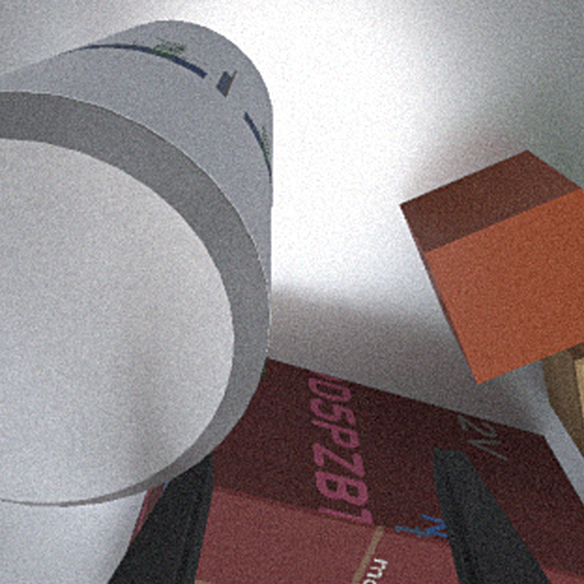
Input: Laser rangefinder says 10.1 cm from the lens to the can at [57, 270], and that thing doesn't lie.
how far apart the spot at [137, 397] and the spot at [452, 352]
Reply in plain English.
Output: The straight-line distance between the spot at [137, 397] and the spot at [452, 352] is 21.2 cm.
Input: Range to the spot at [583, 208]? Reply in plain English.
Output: The distance between the lens and the spot at [583, 208] is 22.1 cm.
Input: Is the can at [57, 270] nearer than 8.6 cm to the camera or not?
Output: No
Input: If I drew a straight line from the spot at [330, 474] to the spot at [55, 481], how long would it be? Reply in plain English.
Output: The segment joining the spot at [330, 474] and the spot at [55, 481] has a length of 14 cm.
